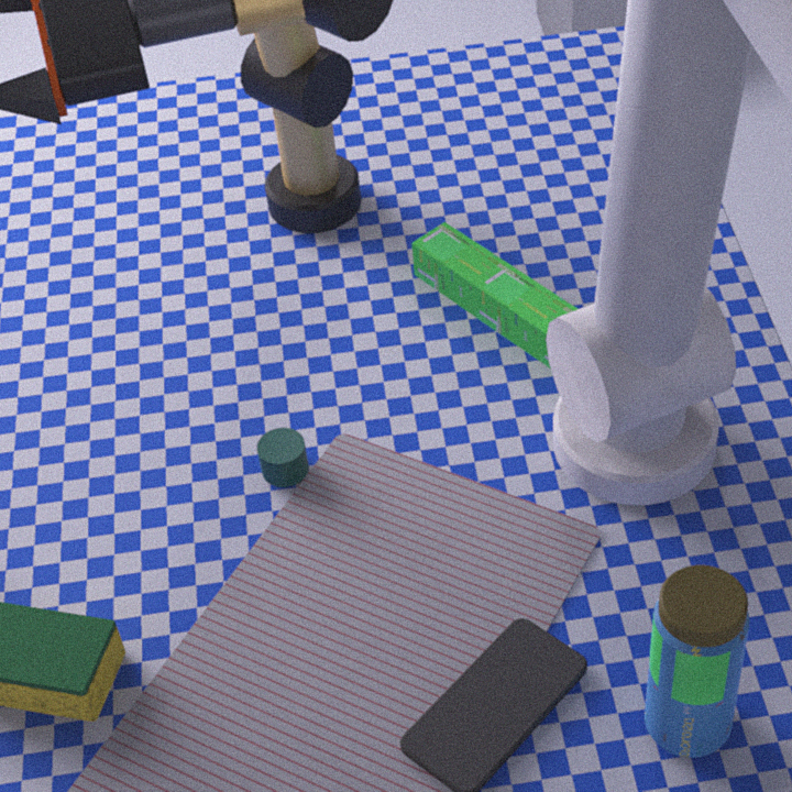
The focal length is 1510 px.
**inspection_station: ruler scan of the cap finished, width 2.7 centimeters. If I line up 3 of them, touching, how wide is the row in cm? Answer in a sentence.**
That would be 8.1 centimeters.

